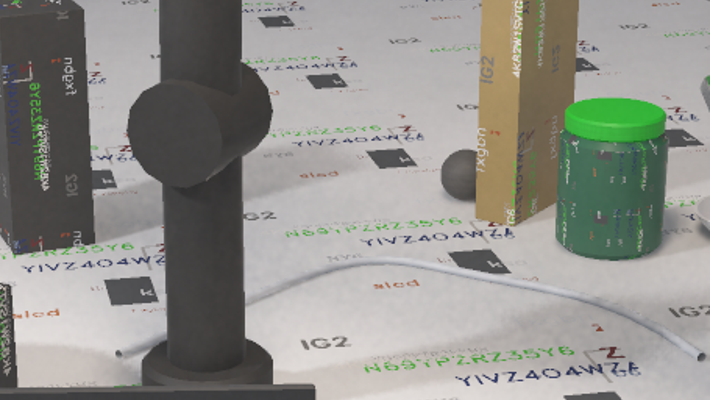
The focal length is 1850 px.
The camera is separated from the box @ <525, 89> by 4.8 feet.
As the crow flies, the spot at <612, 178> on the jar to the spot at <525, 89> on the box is 0.4 feet.
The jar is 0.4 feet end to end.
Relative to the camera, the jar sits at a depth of 4.5 feet.
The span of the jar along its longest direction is 0.4 feet.
